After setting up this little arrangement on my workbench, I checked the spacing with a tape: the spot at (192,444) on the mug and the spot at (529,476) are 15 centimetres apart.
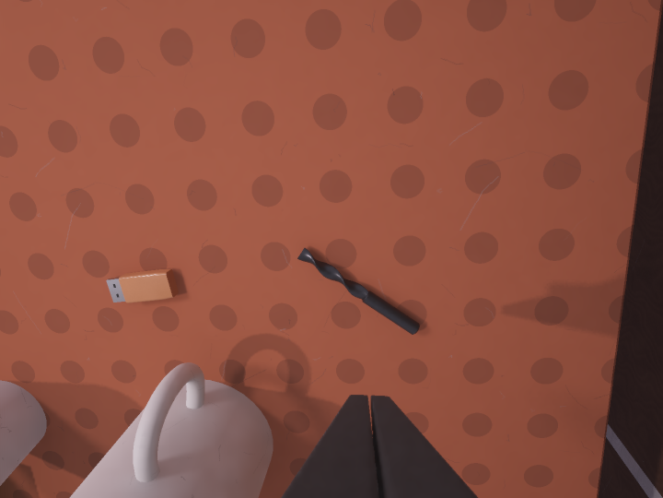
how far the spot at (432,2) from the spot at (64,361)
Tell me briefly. Straight line: 22.4 centimetres.
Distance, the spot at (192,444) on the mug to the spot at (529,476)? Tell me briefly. It's 15 centimetres.
